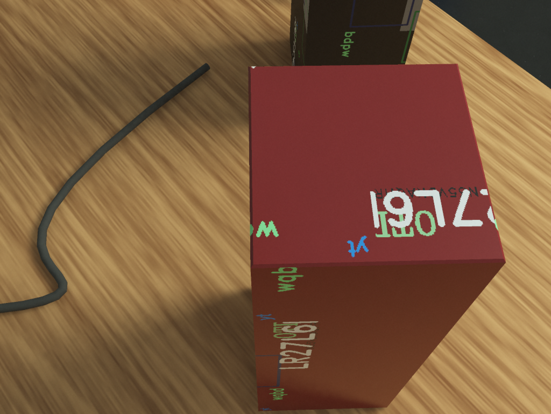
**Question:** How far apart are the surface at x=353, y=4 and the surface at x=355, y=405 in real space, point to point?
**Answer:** 22 cm.

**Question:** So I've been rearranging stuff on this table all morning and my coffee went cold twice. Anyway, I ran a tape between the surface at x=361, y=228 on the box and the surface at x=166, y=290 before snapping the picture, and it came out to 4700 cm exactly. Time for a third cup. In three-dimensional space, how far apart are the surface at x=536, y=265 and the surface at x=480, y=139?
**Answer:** 10 cm.

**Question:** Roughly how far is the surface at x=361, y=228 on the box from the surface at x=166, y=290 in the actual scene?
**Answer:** It looks closer to 22 cm, so I'd double-check that 4700 cm.

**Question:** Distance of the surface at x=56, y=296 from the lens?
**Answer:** 35 cm.

